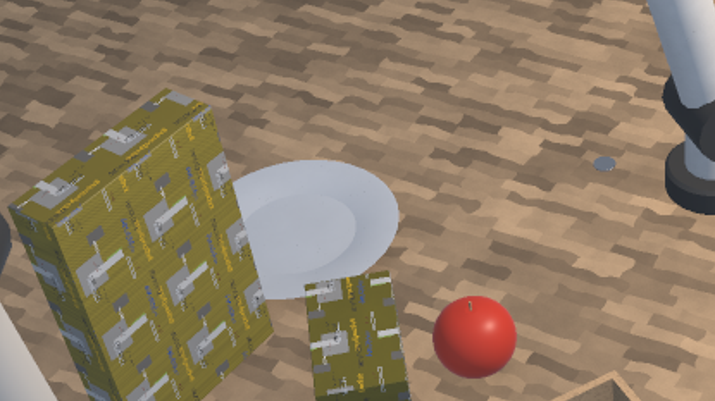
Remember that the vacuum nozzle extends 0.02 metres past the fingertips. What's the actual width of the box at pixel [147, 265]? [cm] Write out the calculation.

Distance: about 133.9 cm
Opposite edges: (54, 313), (244, 232)
Size in the image = sqrt((244 - 54)^2 + (313 - 232)^2) = 207 px
Focal length: about 1450 px
Physical size = distance * size in the image / focal length = 133.9 * 207 / 1450 = 19.1 cm
